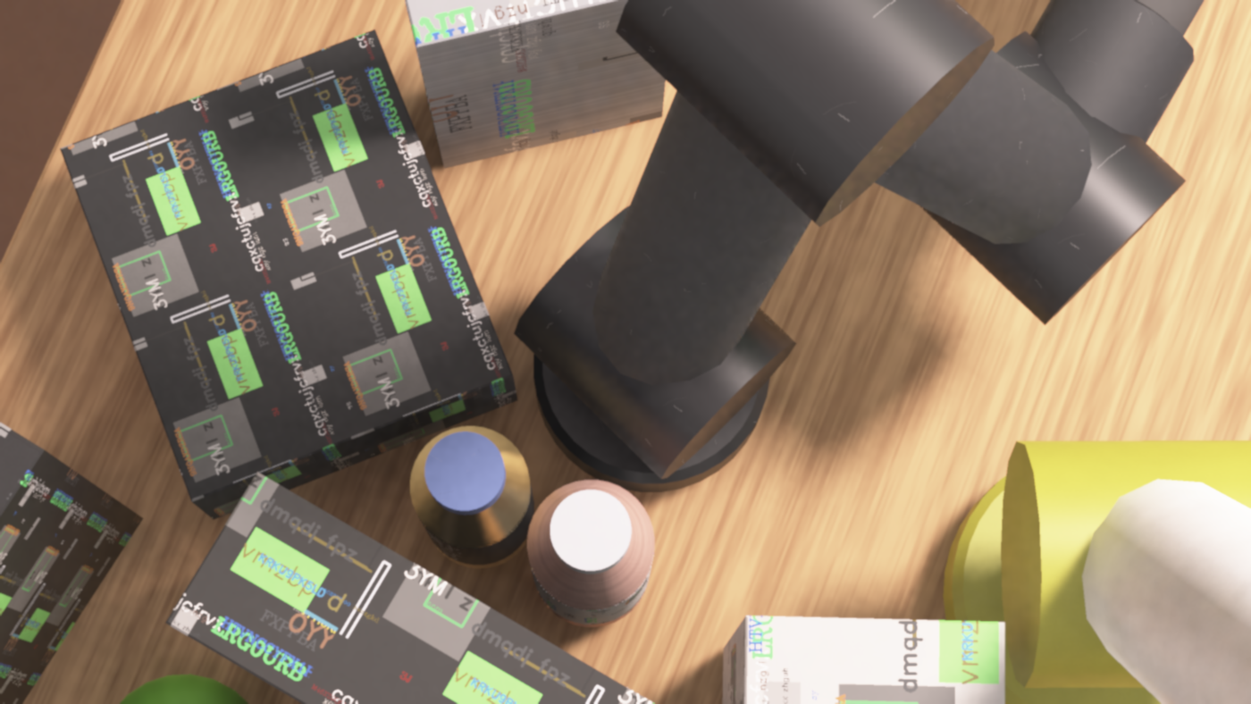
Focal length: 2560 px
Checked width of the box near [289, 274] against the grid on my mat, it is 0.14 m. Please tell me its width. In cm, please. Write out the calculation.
Physical size = 14.0 cm (given)
There's nothing to calculate: the width is 14.0 cm.
